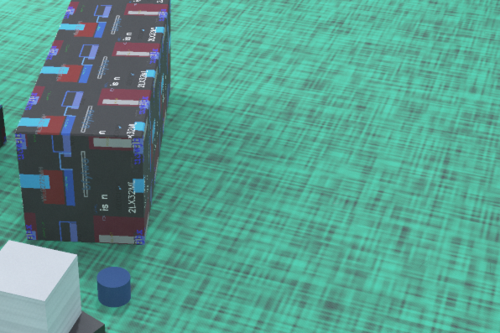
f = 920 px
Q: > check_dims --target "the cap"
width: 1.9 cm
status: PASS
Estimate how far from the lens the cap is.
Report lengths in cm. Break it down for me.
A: Real size ~ 1.9 cm (from the question)
Opposite edges: (97, 287), (130, 287)
Size in the image = 130 - 97 = 33 px
Distance from the camera = focal length * real size / size in the image = 920 * 1.9 / 33 = 53.0 cm
